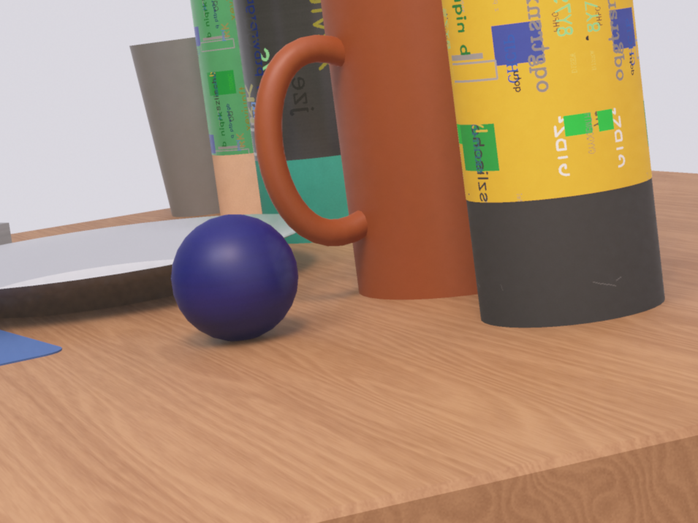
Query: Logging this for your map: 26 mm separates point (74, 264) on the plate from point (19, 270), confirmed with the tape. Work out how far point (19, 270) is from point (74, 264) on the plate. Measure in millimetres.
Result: No need to estimate: it's 26 mm.
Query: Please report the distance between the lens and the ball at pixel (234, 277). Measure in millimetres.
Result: It's 597 mm away.
